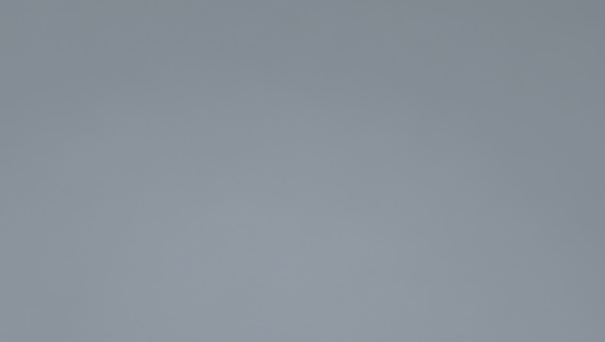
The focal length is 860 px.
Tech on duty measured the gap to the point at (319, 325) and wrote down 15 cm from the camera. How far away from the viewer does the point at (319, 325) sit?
15 cm

